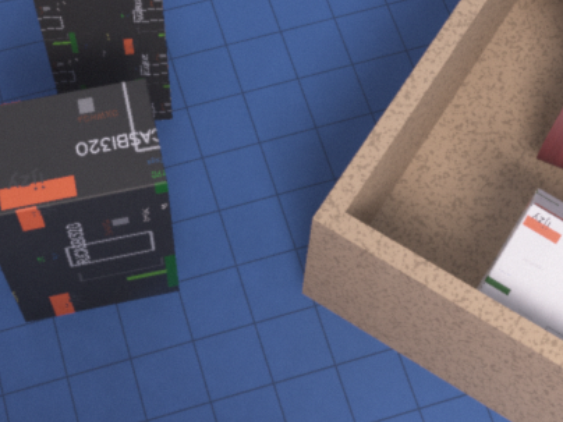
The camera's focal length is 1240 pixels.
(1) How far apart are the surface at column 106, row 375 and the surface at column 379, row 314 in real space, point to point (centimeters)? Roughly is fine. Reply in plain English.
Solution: Measured in 3D, the distance from the surface at column 106, row 375 to the surface at column 379, row 314 is 17 centimeters.
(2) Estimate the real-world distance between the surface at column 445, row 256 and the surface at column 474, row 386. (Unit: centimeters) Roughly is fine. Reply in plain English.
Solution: From the surface at column 445, row 256 to the surface at column 474, row 386 it is 9 centimeters.
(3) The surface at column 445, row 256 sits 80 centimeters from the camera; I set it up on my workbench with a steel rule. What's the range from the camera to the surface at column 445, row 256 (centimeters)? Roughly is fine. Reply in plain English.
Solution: The camera sees the surface at column 445, row 256 at a depth of 80 centimeters.
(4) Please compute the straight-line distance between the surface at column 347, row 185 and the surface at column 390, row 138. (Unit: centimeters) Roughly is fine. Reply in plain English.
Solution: The surface at column 347, row 185 and the surface at column 390, row 138 are 4 centimeters apart.
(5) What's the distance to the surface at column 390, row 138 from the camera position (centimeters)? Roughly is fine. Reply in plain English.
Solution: In camera coordinates, the surface at column 390, row 138 has a depth of 70 centimeters.
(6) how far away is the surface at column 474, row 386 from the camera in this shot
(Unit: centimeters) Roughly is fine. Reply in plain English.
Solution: The surface at column 474, row 386 has a depth from the camera of 75 centimeters.
